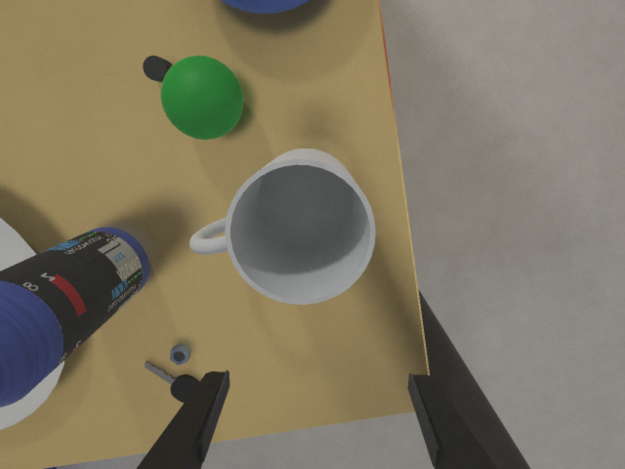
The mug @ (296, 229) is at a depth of 0.33 m.
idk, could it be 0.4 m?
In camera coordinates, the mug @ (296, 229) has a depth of 0.33 m.
